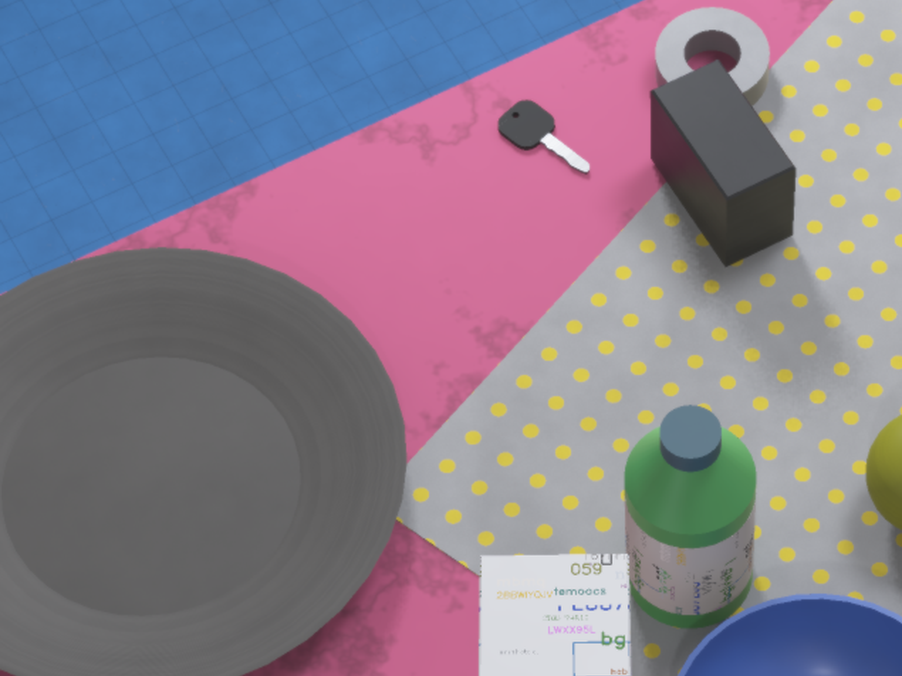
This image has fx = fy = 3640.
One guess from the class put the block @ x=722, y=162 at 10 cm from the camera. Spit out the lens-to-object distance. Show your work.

Actual span ≈ 10.5 cm
Endpoints: (668, 82), (777, 242)
Span in pixels = √((777 - 668)² + (242 - 82)²) = 194 px
Depth = focal length × actual span / span in pixels = 3640 × 10.5 / 194 = 197.0 cm
